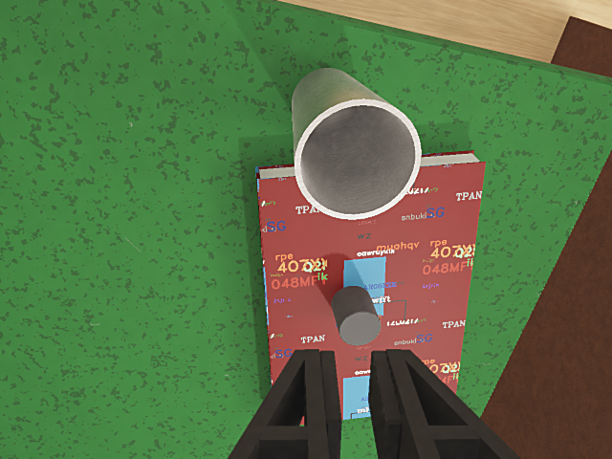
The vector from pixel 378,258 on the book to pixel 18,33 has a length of 27 centimeters.
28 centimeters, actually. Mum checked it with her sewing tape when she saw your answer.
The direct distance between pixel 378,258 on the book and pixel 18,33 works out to 28 centimeters.
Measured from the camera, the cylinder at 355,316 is 43 centimeters away.
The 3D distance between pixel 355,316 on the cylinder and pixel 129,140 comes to 20 centimeters.
